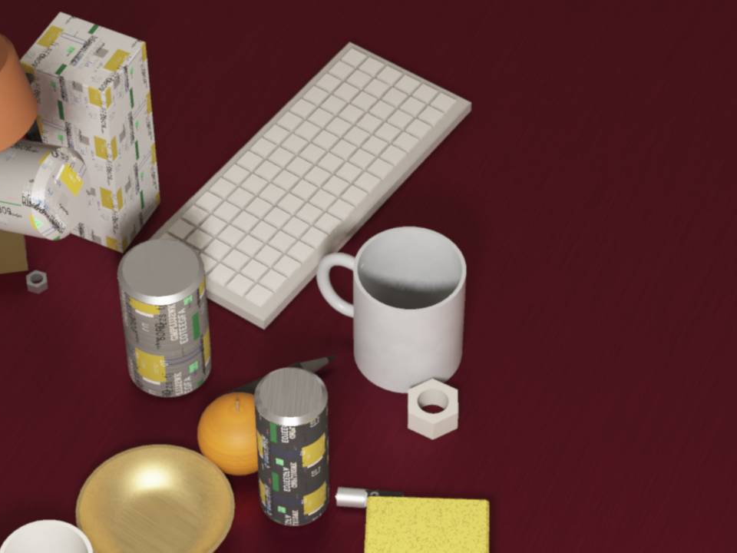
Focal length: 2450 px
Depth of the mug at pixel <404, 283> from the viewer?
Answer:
1.97 m
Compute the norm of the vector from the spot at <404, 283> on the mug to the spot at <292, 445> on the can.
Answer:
0.24 m
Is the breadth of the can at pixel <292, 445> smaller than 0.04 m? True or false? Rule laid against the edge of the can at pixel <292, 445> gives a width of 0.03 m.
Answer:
true
